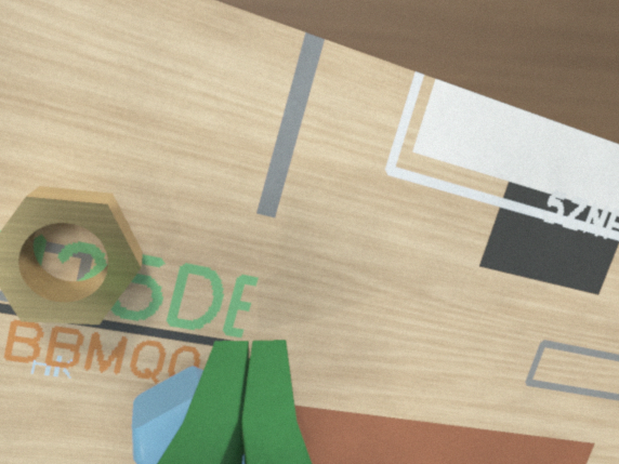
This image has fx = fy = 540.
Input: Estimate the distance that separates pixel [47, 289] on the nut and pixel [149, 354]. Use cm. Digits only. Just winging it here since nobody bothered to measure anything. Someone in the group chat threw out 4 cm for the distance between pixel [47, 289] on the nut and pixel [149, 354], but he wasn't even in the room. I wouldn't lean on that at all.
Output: 3
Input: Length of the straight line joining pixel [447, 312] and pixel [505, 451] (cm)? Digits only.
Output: 5
